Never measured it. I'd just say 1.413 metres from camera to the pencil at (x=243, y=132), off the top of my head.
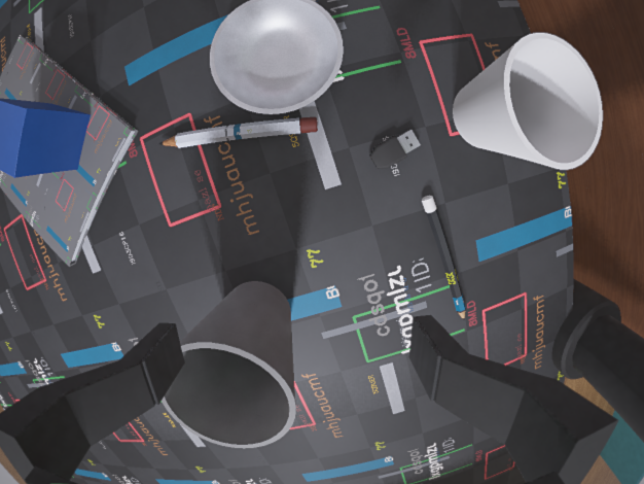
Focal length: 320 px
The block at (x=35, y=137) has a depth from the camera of 0.134 metres.
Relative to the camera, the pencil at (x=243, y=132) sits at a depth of 0.189 metres.
